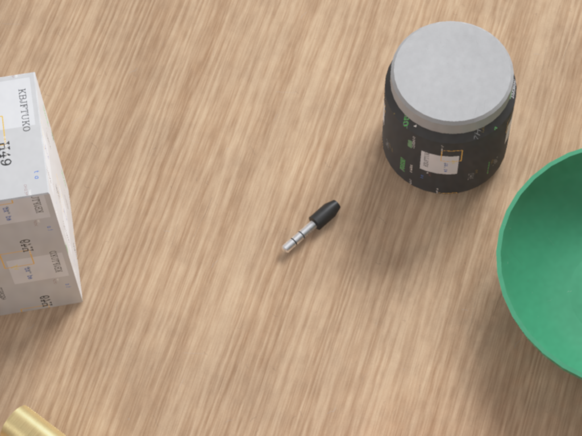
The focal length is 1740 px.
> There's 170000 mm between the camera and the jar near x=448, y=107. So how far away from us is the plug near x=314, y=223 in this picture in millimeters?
1221 mm
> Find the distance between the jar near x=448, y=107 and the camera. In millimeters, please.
It looks closer to 1158 mm, so I'd double-check that 170000 mm.
